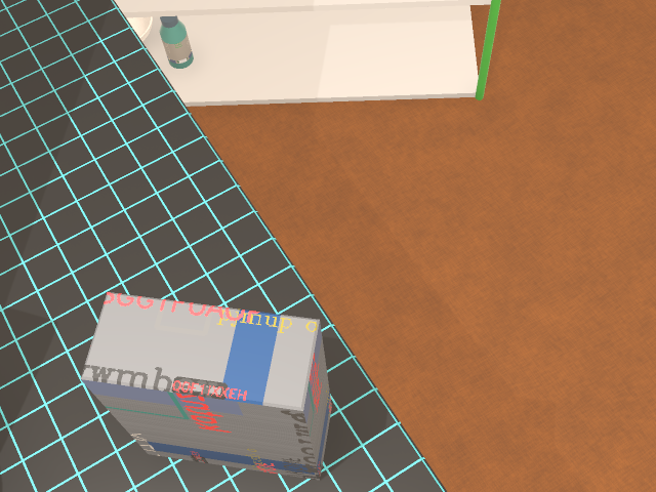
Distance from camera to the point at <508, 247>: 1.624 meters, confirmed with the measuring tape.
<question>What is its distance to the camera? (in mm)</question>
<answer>1624 millimeters</answer>
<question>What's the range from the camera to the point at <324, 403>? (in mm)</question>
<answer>372 millimeters</answer>
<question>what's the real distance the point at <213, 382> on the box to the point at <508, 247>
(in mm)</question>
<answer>1375 millimeters</answer>
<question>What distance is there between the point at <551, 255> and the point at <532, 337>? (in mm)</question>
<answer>176 millimeters</answer>
